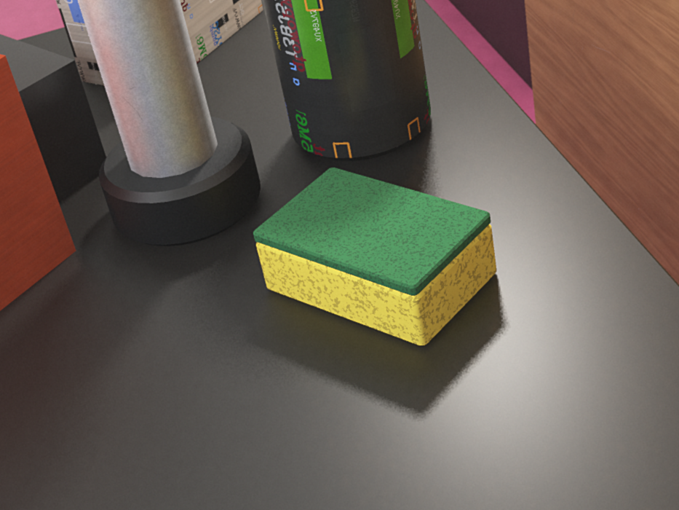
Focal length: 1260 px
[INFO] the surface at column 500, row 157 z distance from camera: 69 centimetres
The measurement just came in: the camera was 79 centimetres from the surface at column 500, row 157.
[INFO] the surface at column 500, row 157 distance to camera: 79 centimetres
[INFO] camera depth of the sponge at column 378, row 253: 66 centimetres
